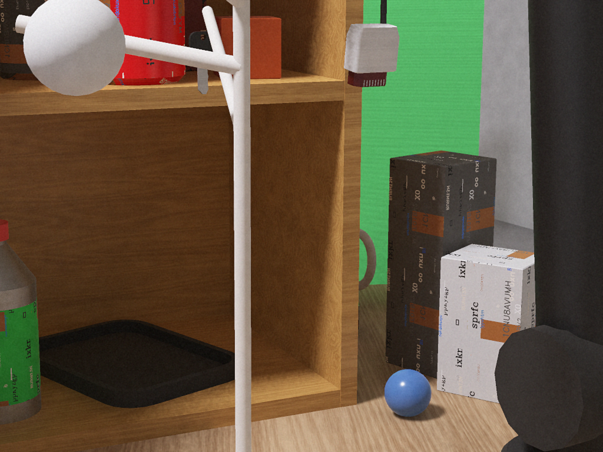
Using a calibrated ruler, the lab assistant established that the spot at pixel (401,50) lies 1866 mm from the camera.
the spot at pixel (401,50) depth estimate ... 1866 mm
